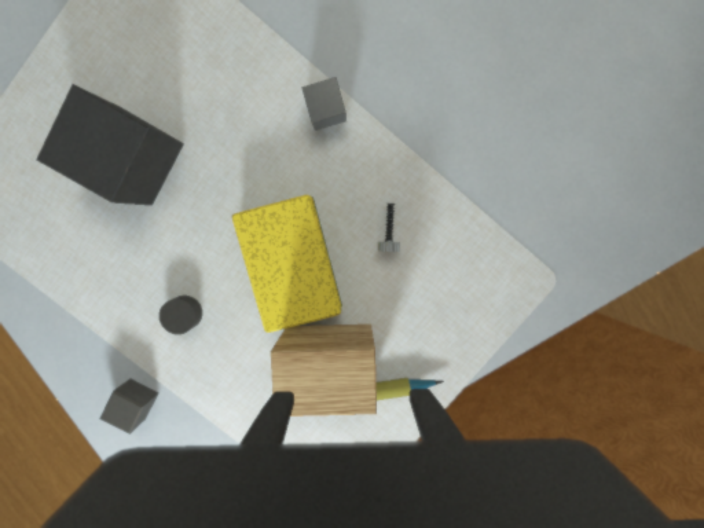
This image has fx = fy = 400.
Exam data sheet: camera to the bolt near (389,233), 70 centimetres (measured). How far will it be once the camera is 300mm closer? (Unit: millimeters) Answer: 400mm.
